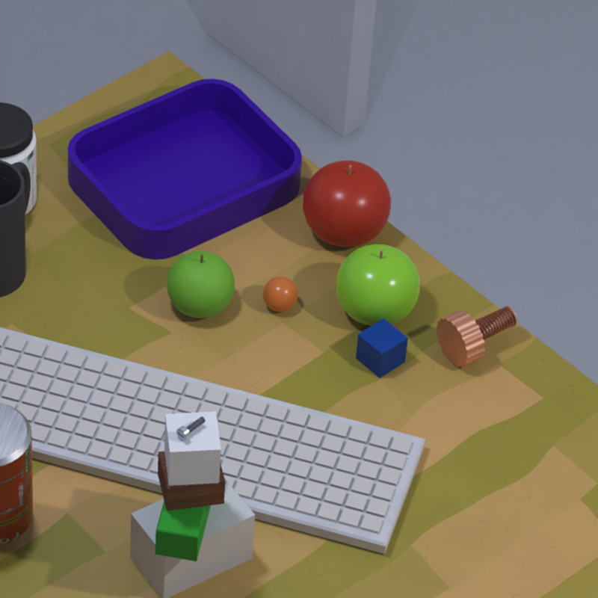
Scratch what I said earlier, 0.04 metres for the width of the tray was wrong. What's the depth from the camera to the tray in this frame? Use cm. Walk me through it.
Real span ≈ 20.2 cm
Edges: (90, 210), (276, 125)
Span in pixels = √((276 - 90)² + (210 - 125)²) = 205 px
Focal length ≈ 2940 px
Depth = focal length · real span / span in pixels = 2940 · 20.2 / 205 = 289.7 cm
